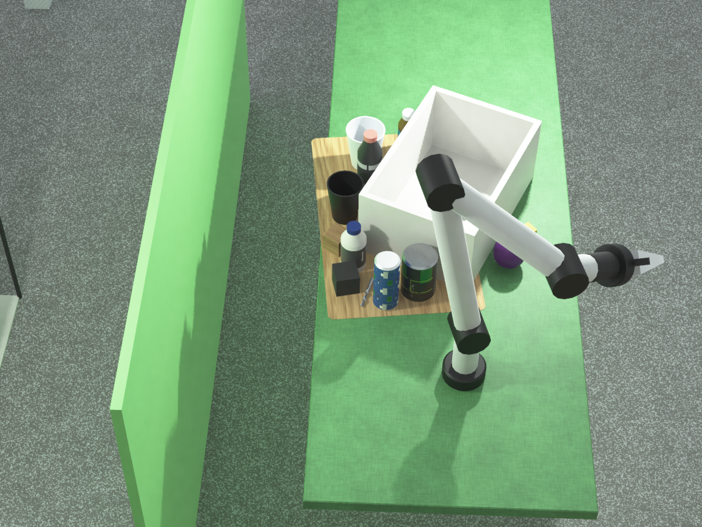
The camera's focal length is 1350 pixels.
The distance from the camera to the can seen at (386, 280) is 2.7 m.
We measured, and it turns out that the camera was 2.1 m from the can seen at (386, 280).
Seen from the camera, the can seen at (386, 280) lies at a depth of 2.1 m.
